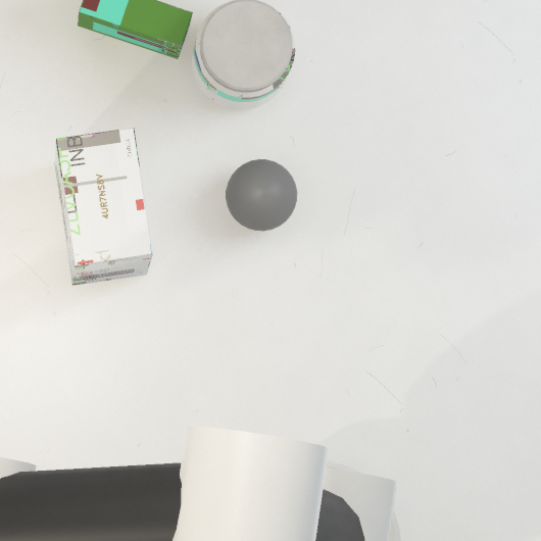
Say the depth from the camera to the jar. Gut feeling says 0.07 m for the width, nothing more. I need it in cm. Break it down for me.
Physical size ≈ 7.7 cm
Edges: (196, 38), (289, 69)
Size in the image = sqrt((289 - 196)^2 + (69 - 38)^2) = 98 px
Focal length ≈ 4290 px
Distance from the camera = focal length * physical size / size in the image = 4290 * 7.7 / 98 = 337.1 cm
